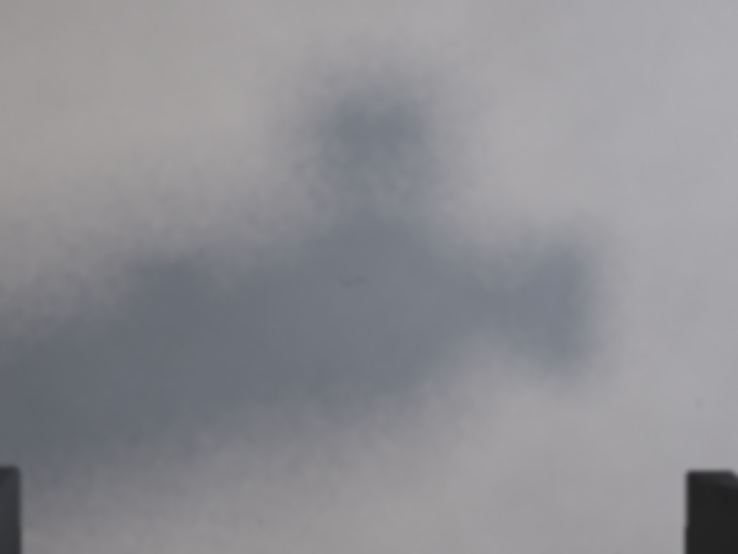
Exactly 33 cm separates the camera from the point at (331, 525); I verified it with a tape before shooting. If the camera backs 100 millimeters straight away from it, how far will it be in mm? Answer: 430 millimeters
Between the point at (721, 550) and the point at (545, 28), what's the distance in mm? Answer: 227 millimeters
